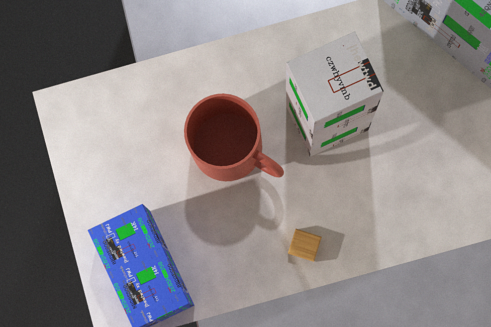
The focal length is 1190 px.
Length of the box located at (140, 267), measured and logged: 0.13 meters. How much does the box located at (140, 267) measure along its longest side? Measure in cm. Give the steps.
Real span ≈ 13.0 cm (as stated)
Answer: 13.0 cm
